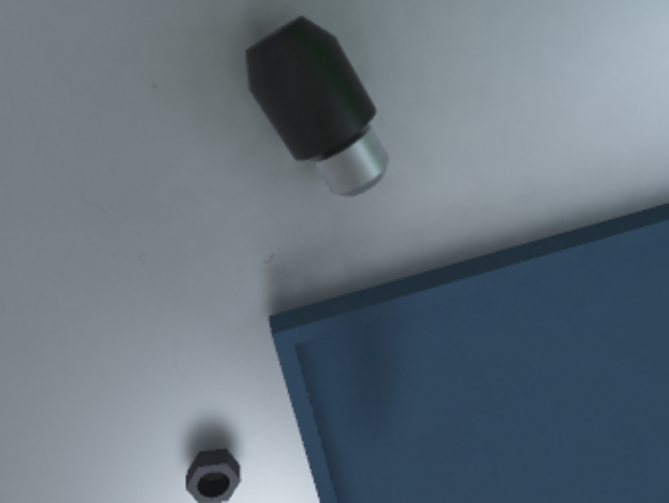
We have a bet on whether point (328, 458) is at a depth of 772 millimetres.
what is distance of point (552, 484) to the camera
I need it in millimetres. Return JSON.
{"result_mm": 199}
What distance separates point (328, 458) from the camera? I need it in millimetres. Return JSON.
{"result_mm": 178}
